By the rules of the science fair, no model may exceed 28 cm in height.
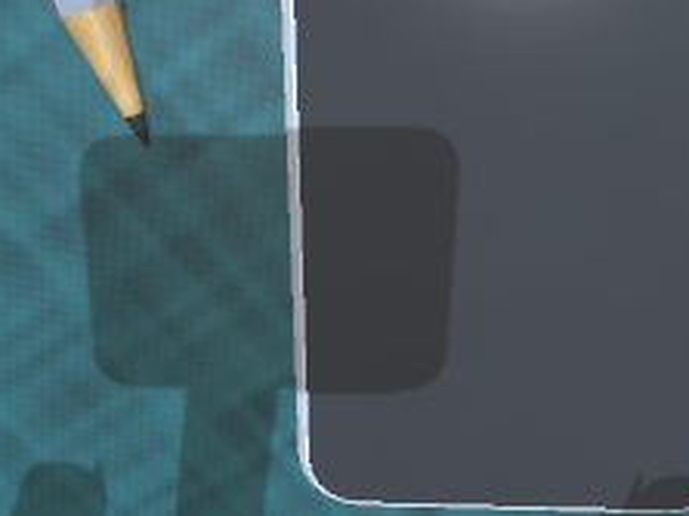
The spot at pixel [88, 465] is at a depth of 18.5 cm.
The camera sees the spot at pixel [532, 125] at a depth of 14.1 cm.
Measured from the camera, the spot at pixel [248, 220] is 16.1 cm away.
